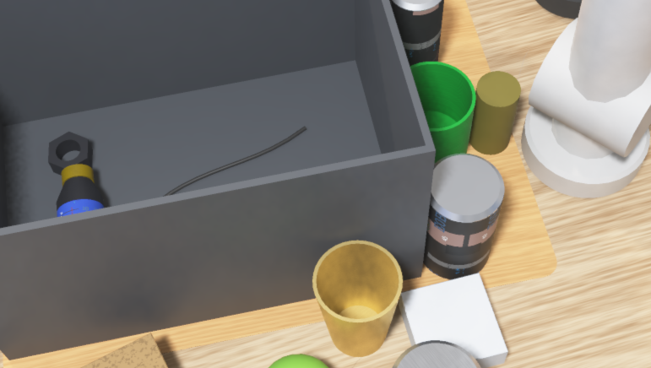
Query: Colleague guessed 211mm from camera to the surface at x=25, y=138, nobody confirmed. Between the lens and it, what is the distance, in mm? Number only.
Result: 1016
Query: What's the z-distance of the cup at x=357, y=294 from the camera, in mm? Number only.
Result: 895
